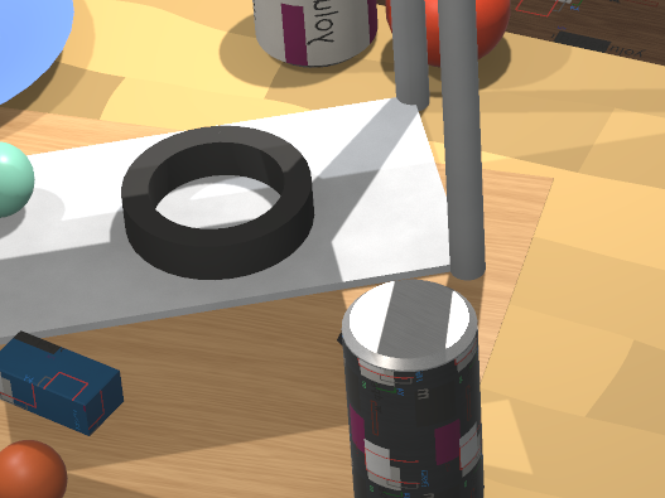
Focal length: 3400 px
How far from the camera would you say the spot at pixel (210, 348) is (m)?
1.82 meters
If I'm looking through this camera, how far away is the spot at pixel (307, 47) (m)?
1.99 meters
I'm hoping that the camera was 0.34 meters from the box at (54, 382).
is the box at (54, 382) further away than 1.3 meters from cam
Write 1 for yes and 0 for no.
1
